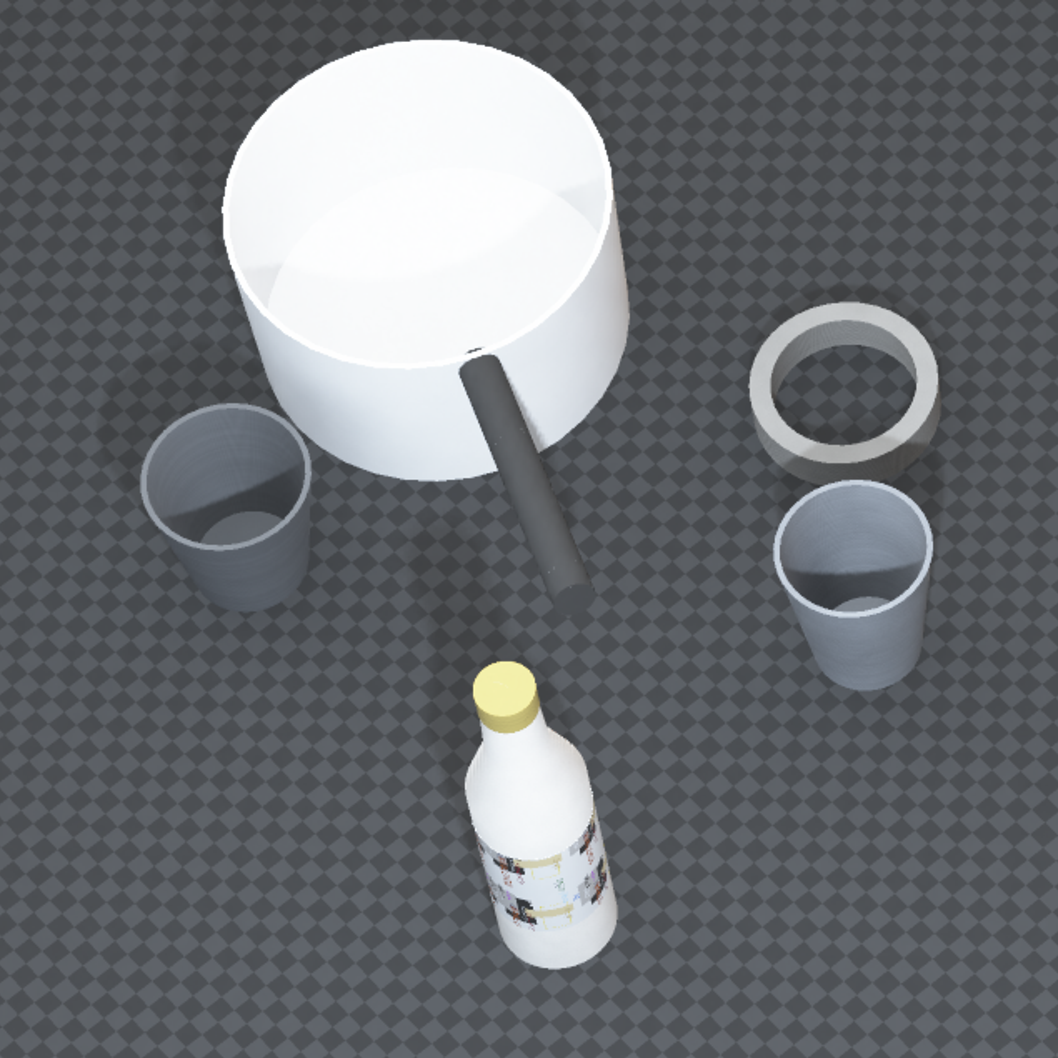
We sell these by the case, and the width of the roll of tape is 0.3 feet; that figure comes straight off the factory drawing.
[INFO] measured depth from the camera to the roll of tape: 12.5 feet.
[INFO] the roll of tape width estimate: 0.3 feet.
